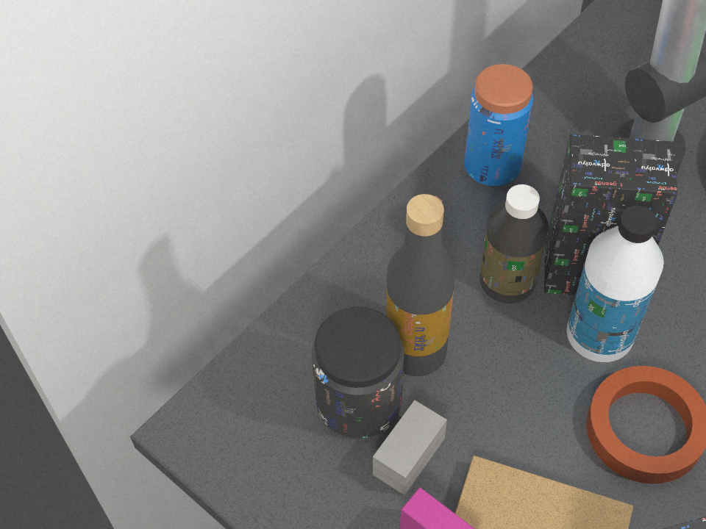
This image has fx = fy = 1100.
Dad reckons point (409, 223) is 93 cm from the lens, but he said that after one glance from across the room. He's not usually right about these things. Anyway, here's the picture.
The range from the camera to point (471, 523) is 95.7 cm.
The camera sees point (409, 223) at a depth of 88.8 cm.
